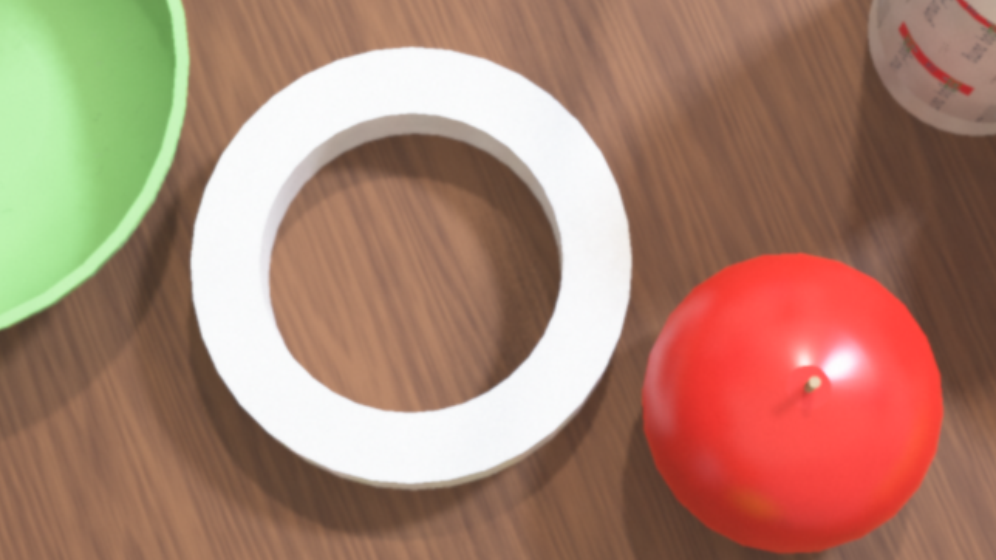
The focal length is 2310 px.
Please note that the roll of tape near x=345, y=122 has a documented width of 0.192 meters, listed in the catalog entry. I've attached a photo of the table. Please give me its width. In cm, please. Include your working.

Real span = 19.2 cm (as stated)
No estimate is needed, so the answer is 19.2 cm.
